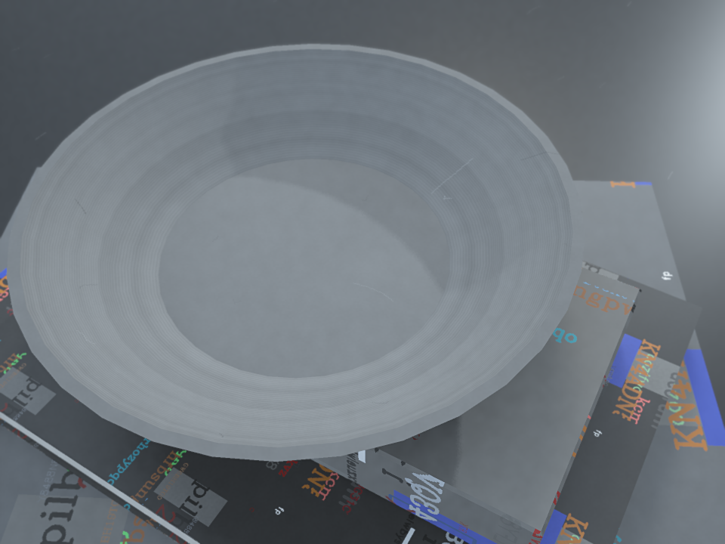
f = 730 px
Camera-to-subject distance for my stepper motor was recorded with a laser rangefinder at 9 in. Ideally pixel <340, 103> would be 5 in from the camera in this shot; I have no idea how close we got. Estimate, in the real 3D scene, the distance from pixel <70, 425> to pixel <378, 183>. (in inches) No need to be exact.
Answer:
4 in.
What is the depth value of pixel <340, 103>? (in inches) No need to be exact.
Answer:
9 in.
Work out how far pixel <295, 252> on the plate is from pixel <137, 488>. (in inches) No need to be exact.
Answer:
3 in.
